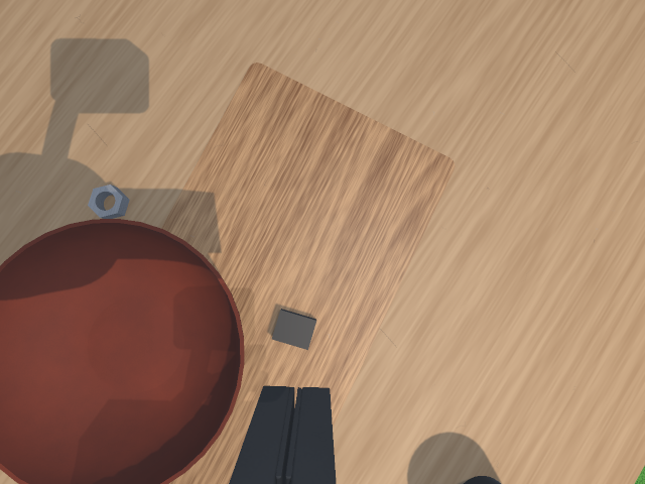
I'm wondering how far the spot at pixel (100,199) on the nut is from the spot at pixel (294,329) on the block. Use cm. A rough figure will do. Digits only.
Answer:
20
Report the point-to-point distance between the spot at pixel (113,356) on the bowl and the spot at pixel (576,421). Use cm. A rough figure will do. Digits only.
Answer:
41
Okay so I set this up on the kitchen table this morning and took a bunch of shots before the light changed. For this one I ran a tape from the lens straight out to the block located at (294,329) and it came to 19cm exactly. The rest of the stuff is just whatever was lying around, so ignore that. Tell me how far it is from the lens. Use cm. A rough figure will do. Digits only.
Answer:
19
